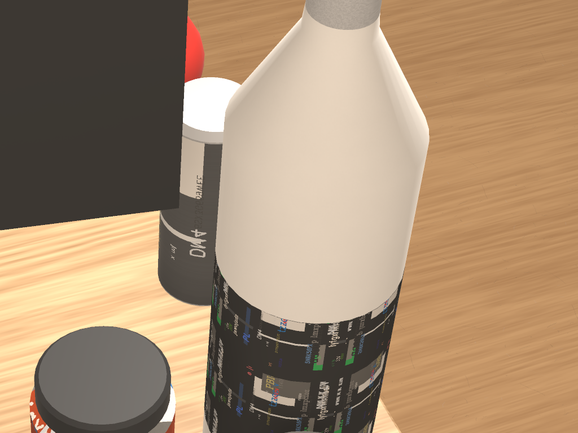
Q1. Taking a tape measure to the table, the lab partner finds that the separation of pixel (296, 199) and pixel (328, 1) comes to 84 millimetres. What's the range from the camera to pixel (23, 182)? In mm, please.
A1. 746 millimetres

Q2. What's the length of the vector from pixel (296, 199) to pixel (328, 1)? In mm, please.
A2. 84 millimetres

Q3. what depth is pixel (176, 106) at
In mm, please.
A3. 737 millimetres

